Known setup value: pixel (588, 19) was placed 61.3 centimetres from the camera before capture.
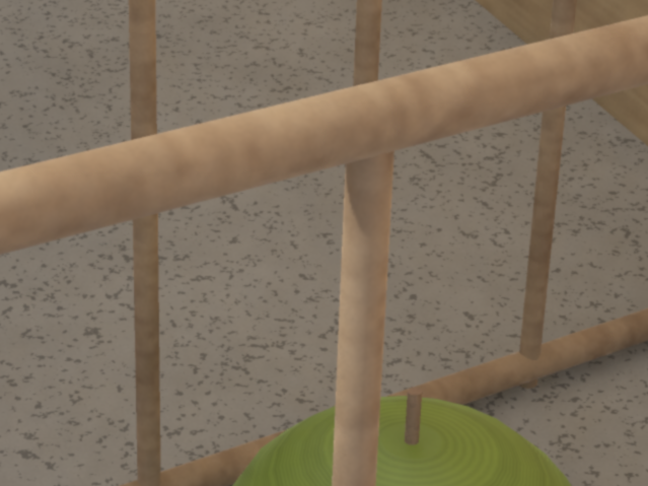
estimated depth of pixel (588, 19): 61.3 centimetres
